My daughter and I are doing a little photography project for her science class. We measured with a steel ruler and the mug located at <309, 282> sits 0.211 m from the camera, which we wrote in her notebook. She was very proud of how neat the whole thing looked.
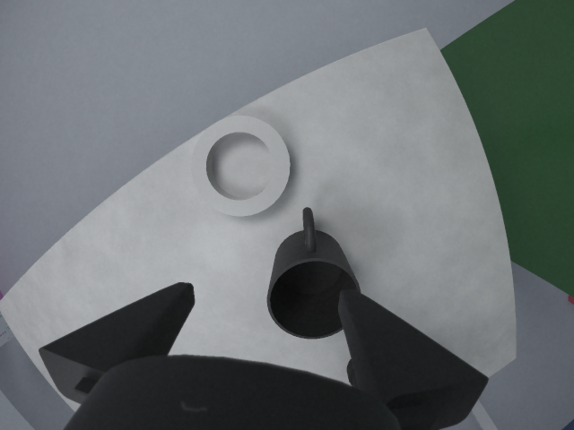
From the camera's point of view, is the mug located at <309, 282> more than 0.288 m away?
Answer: nope
